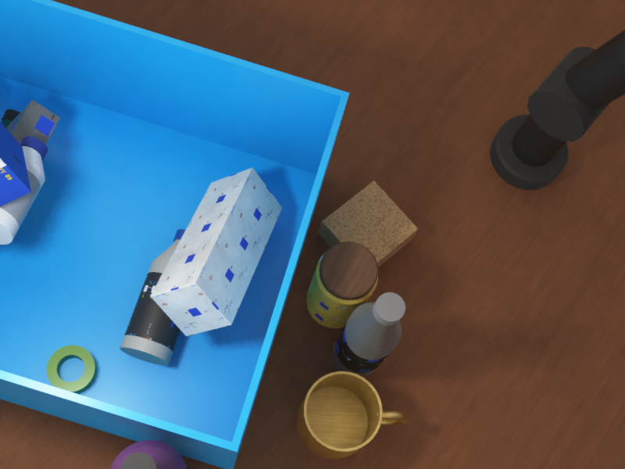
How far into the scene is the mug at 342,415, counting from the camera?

1065 mm.

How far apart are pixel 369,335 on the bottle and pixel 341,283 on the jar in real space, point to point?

75 mm.

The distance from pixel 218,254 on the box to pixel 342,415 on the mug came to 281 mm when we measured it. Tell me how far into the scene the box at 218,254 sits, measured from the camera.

1059 mm.

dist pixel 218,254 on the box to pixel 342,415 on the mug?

281 mm.

